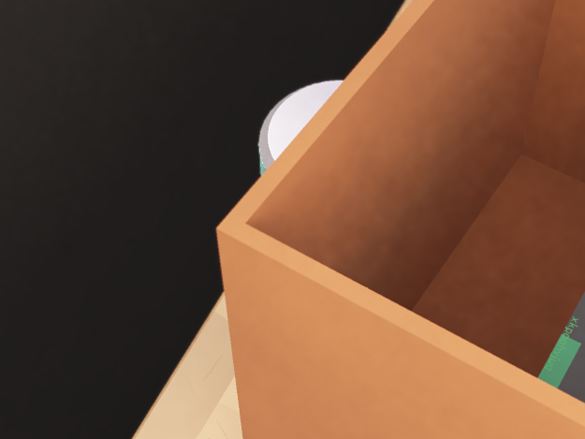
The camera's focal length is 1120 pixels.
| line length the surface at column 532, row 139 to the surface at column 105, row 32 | 23 inches |
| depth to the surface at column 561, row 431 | 11.7 inches |
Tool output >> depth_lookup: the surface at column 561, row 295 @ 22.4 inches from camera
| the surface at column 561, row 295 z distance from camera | 22.4 inches |
